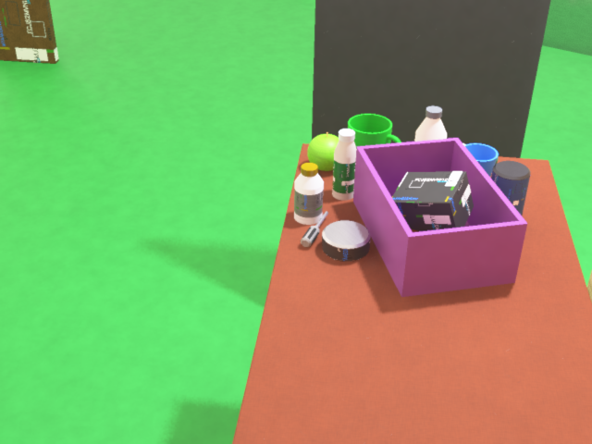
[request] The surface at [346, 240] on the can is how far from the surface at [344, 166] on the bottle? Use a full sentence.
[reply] Measured point to point, the surface at [344, 166] on the bottle and the surface at [346, 240] on the can are 0.19m apart.
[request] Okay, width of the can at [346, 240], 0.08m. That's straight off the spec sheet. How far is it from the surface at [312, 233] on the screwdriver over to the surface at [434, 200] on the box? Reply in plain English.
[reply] Straight-line distance, the surface at [312, 233] on the screwdriver to the surface at [434, 200] on the box: 0.23m.
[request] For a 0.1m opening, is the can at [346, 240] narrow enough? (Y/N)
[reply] Y.
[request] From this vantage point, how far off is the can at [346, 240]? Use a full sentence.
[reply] The can at [346, 240] is at a depth of 1.35m.
